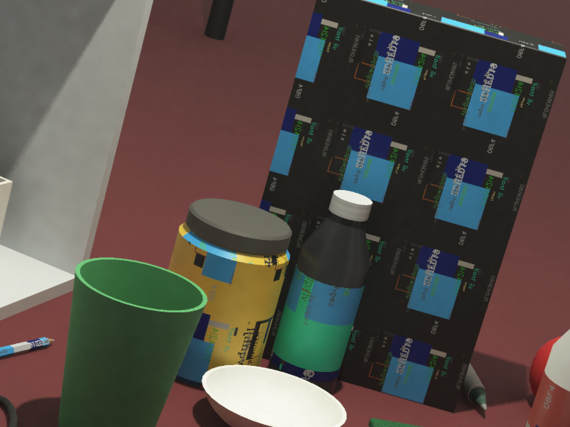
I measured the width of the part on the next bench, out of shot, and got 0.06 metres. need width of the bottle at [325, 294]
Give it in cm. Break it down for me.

Distance from the camera ≈ 139.7 cm
Edges: (292, 278), (360, 298)
Span in pixels = √((360 - 292)² + (298 - 278)²) = 71 px
Focal length ≈ 1880 px
Physical span = distance from the camera × span in pixels / focal length = 139.7 × 71 / 1880 = 5.3 cm
